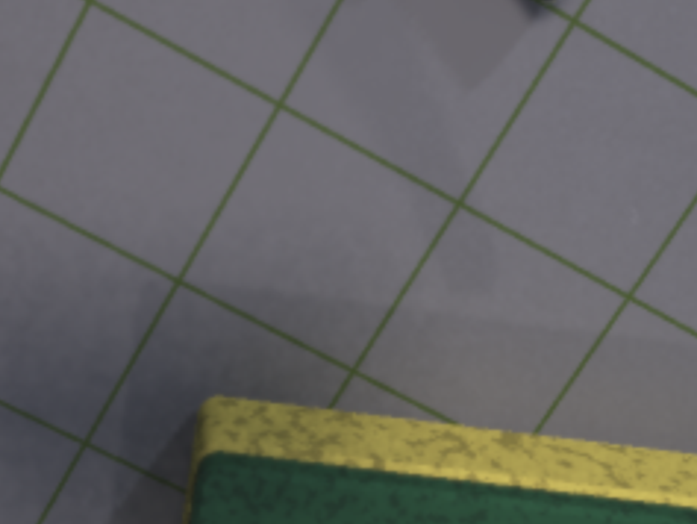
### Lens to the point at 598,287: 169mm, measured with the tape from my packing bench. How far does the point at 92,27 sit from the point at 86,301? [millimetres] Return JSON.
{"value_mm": 38}

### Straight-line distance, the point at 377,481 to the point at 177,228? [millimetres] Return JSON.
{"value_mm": 43}

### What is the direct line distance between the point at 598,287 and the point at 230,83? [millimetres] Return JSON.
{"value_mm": 60}

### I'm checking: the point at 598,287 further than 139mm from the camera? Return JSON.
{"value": true}

